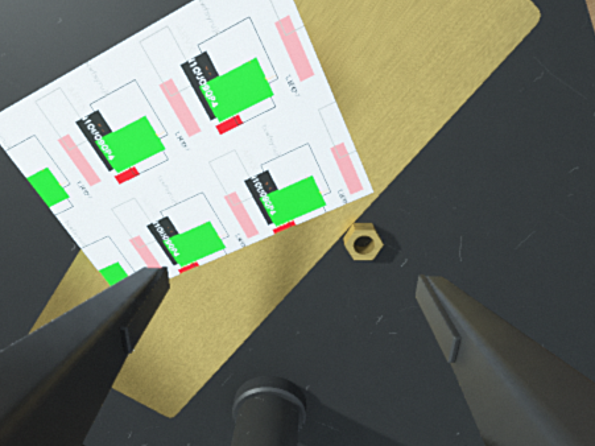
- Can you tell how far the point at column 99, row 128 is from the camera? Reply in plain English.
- The z-distance from the camera to the point at column 99, row 128 is 34.6 cm.
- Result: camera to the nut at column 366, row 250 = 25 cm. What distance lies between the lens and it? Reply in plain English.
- Relative to the camera, the nut at column 366, row 250 sits at a depth of 25 cm.
